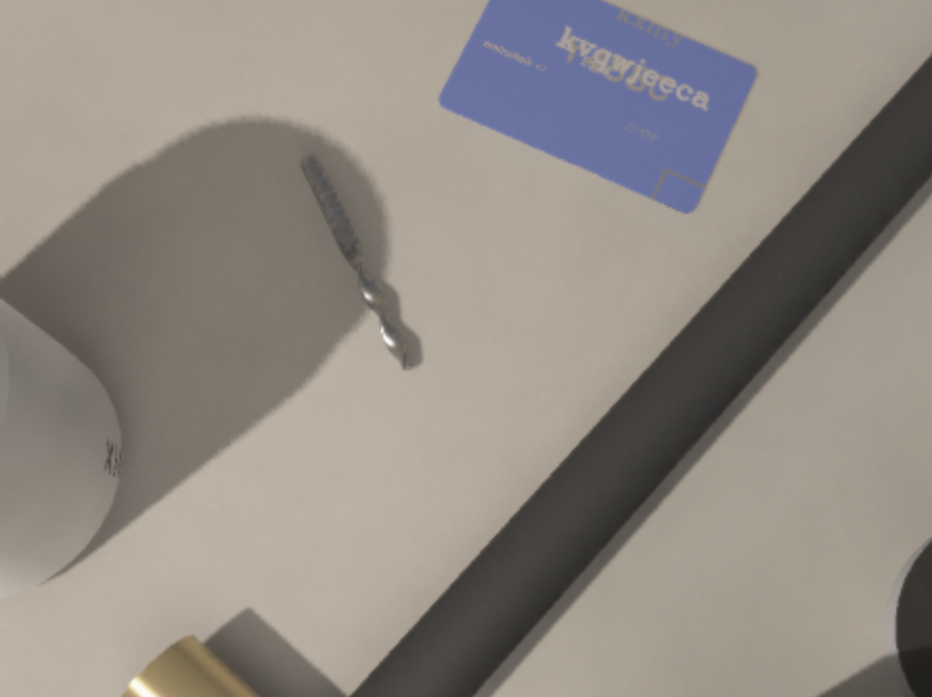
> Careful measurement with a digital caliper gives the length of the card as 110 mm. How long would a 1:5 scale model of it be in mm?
22 mm
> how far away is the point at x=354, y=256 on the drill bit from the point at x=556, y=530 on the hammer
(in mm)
135 mm
